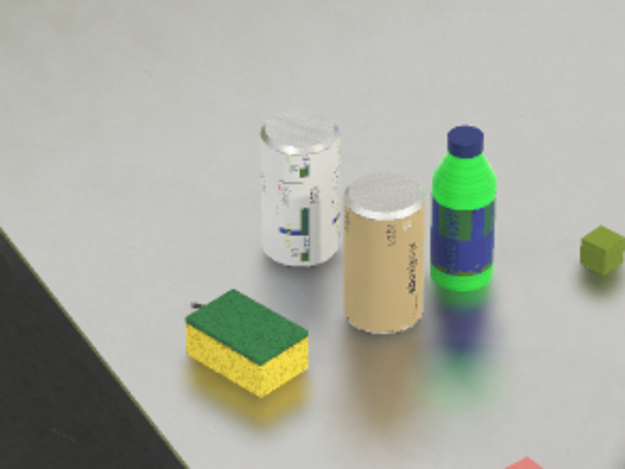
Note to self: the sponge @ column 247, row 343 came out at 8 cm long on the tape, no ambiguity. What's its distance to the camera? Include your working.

Physical span = 8.0 cm, as given
Edges: (195, 312), (298, 372)
Span in the image = √((298 − 195)² + (372 − 312)²) = 119 px
Focal length ≈ 3030 px
Depth = focal length × physical span / span in the image = 3030 × 8.0 / 119 = 203.7 cm
